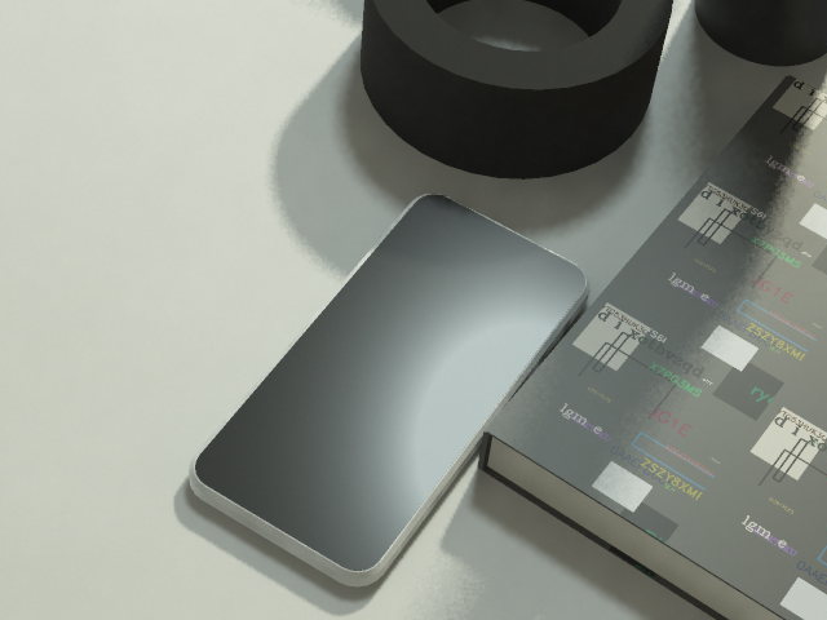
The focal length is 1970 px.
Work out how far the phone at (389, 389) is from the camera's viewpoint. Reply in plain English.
The camera is 65.4 cm from the phone at (389, 389).
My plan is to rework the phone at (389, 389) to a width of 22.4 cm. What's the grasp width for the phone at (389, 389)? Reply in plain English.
Around 7.3 cm, I'd say.
